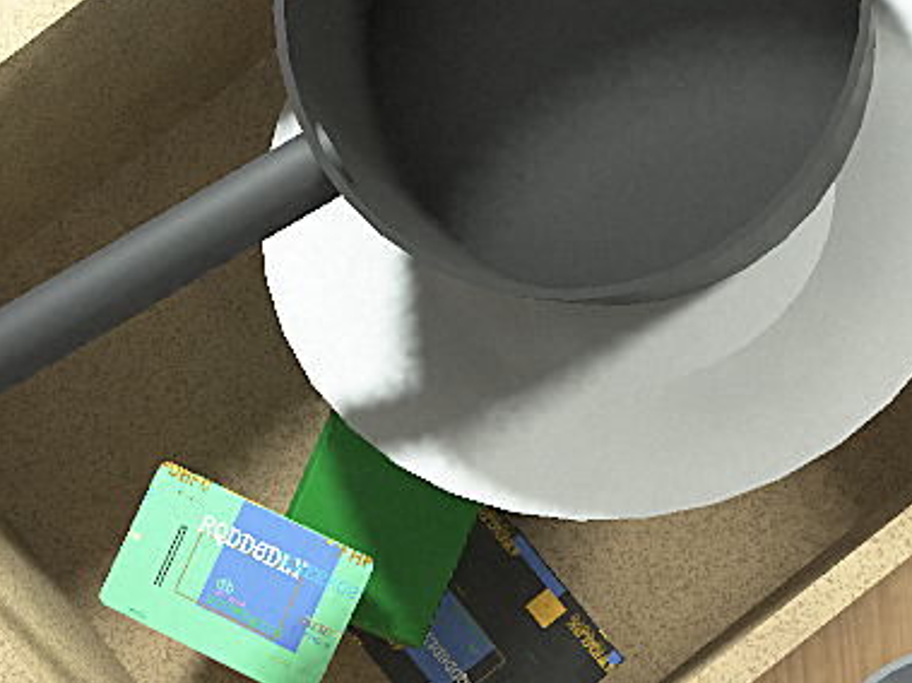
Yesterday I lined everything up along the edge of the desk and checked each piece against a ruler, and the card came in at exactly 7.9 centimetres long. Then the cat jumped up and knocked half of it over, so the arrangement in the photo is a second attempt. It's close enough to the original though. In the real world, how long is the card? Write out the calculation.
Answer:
Real size = 7.9 cm (given)
No estimate is needed, so the answer is 7.9 cm.
